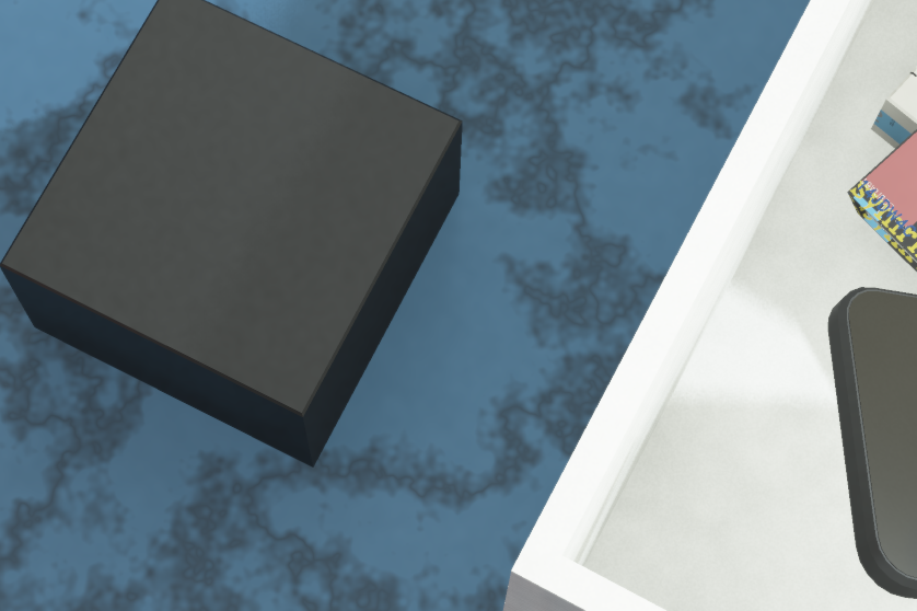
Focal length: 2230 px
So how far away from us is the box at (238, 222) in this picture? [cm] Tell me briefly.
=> Relative to the camera, the box at (238, 222) sits at a depth of 65 cm.
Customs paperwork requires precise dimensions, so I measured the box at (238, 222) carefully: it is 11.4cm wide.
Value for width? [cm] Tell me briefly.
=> The box at (238, 222) measures 11.4 cm across.
